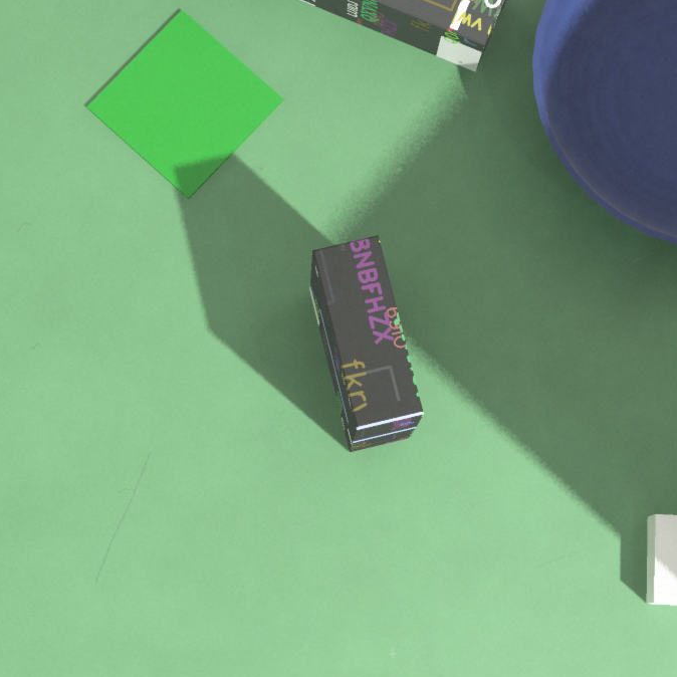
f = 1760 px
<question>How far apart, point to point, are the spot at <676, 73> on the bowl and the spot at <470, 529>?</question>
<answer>Roughly 238 mm.</answer>
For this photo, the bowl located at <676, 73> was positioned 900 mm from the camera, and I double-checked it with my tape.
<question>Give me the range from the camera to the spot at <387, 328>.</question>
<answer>The depth is 784 mm.</answer>
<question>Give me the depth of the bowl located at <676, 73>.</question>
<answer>900 mm.</answer>
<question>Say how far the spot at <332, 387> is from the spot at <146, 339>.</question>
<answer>It comes to 96 mm.</answer>
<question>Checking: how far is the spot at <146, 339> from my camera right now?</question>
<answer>That's 873 mm.</answer>
